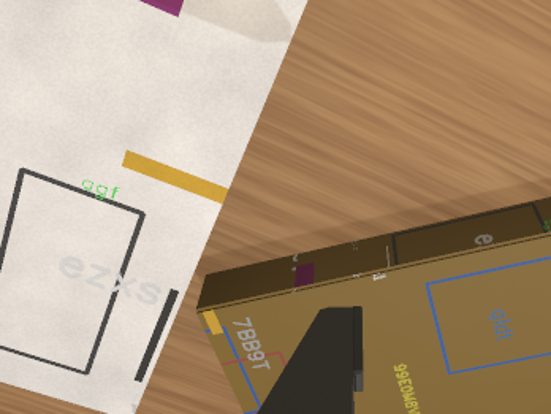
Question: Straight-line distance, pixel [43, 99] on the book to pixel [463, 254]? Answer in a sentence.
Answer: In the real scene, pixel [43, 99] on the book and pixel [463, 254] are separated by 13.3 cm, point to point.

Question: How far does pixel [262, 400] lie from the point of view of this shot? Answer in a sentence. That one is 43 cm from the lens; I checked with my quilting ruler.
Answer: In camera coordinates, pixel [262, 400] has a depth of 43 cm.

